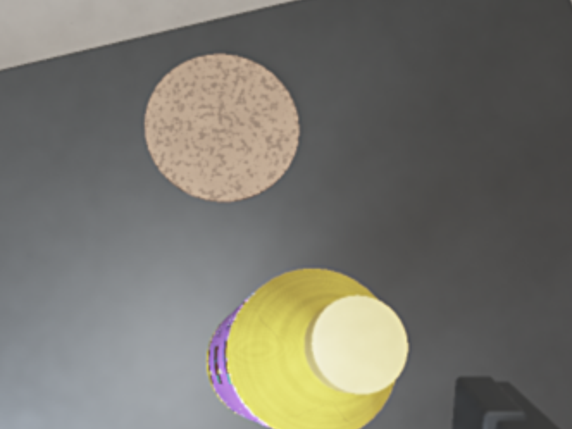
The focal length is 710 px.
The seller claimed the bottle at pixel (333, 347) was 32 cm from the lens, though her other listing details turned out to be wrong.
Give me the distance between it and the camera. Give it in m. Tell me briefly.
The bottle at pixel (333, 347) has a depth from the camera of 0.221 m.
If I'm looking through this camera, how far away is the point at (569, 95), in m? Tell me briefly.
Seen from the camera, the point at (569, 95) lies at a depth of 0.497 m.
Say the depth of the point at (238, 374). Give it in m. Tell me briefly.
In camera coordinates, the point at (238, 374) has a depth of 0.272 m.
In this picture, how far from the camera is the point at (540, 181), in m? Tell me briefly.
Seen from the camera, the point at (540, 181) lies at a depth of 0.478 m.
